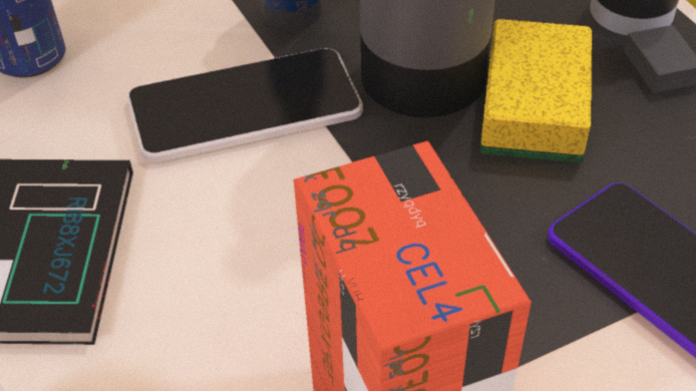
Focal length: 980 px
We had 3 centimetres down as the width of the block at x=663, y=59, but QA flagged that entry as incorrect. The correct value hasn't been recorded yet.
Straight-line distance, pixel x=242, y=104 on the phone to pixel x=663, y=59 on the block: 29 centimetres.
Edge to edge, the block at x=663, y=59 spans 4 centimetres.
